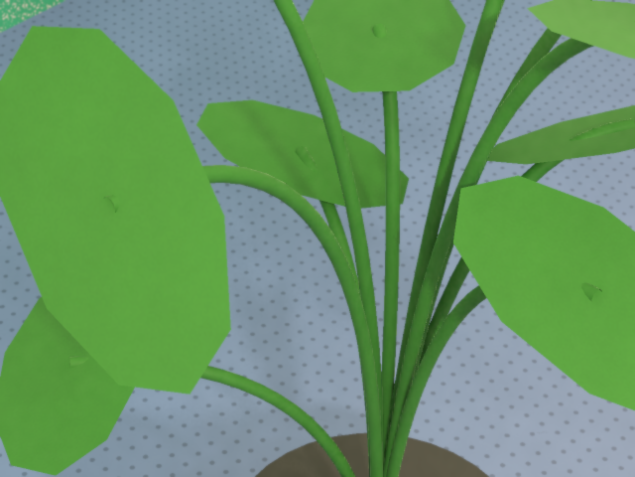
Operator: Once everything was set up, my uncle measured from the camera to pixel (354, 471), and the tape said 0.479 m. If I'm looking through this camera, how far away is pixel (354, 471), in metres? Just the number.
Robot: 0.479
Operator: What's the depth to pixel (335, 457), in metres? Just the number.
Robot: 0.42
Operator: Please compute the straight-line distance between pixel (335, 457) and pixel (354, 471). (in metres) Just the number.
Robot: 0.061
